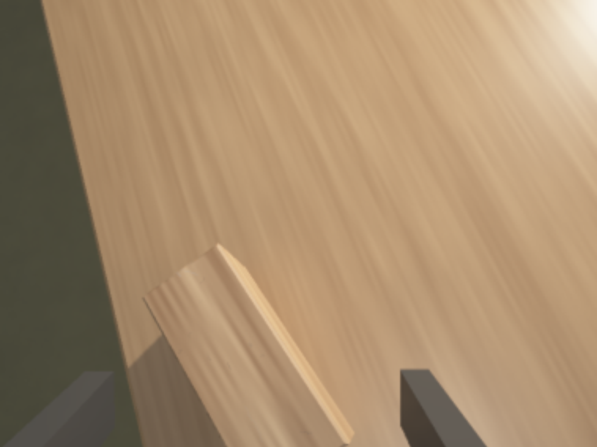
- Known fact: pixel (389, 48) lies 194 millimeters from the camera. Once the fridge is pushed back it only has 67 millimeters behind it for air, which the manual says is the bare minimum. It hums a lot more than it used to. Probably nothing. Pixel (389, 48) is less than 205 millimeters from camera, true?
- yes
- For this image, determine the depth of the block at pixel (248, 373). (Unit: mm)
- The block at pixel (248, 373) is at a depth of 133 millimeters.
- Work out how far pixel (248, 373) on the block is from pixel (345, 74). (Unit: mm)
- The segment joining pixel (248, 373) on the block and pixel (345, 74) has a length of 116 millimeters.
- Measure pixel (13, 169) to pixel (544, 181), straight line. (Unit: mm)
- The direct distance between pixel (13, 169) and pixel (544, 181) works out to 974 millimeters.
